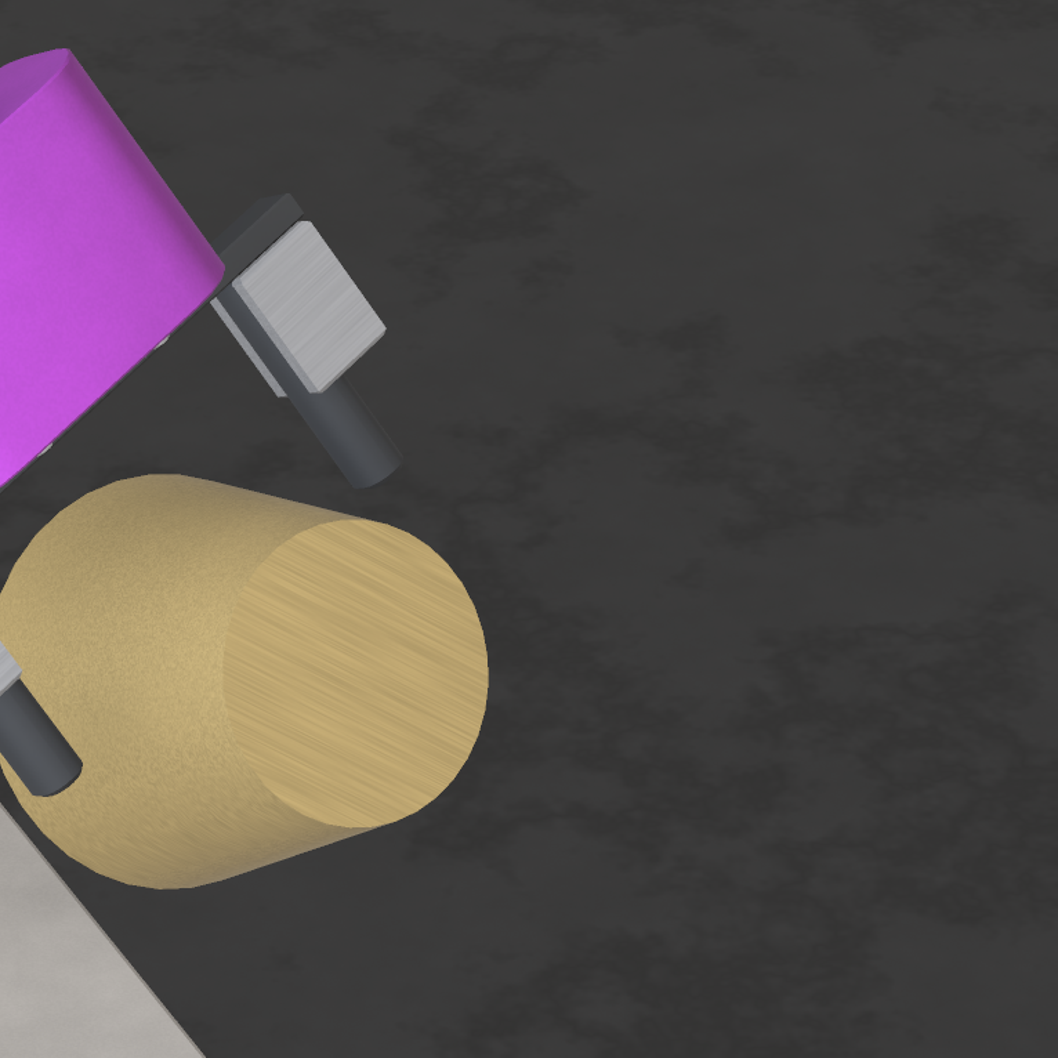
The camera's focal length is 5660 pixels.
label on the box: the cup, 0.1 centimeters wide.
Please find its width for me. That 0.1 centimeters doesn't fit this picture. I'd estimate 9.4 centimeters.
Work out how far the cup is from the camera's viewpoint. 110.1 centimeters.
